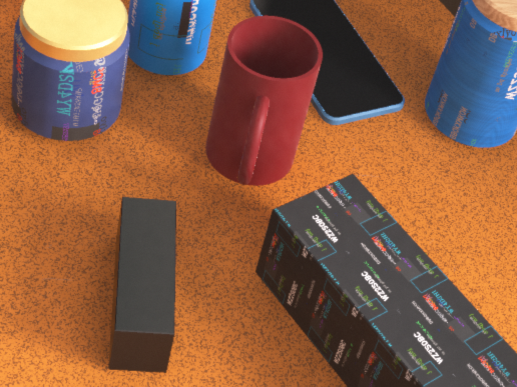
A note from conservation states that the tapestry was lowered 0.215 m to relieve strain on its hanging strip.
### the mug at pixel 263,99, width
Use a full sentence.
The true width of the mug at pixel 263,99 is 0.065 m.

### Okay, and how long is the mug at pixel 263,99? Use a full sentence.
The overall length of the mug at pixel 263,99 works out to 0.123 m.

